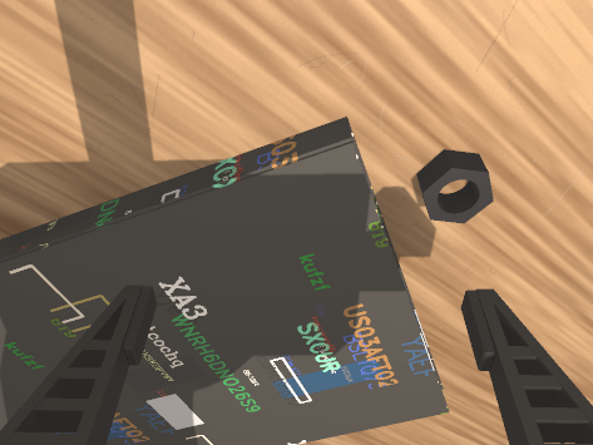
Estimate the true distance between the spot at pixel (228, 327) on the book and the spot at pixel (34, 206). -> Approximately 7.7 cm.
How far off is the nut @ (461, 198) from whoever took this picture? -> Approximately 16.9 cm.
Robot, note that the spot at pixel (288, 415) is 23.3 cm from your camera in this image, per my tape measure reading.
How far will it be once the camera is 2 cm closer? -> 21.3 cm.
